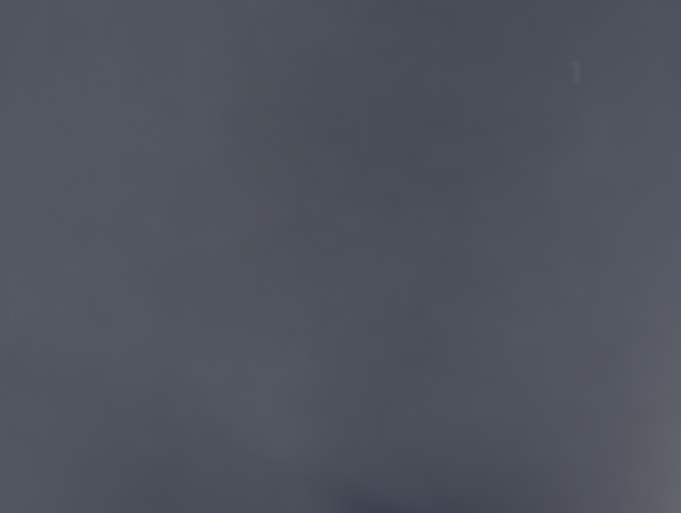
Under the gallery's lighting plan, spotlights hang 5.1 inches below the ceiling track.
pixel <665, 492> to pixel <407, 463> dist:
2.8 inches
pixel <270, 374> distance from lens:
9.4 inches
